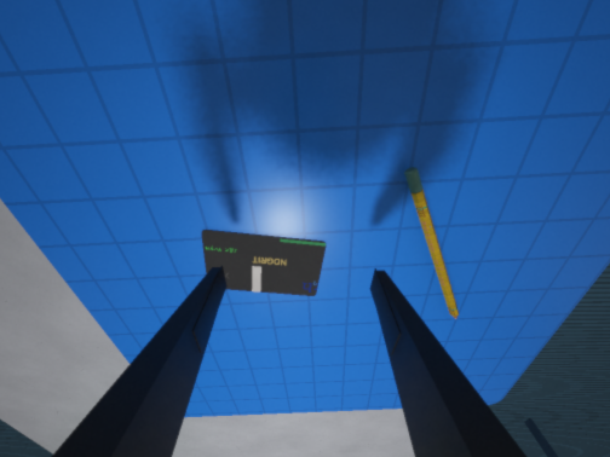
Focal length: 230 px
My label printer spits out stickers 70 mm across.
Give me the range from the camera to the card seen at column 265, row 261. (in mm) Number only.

170

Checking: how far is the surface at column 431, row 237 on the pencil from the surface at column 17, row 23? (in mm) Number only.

237

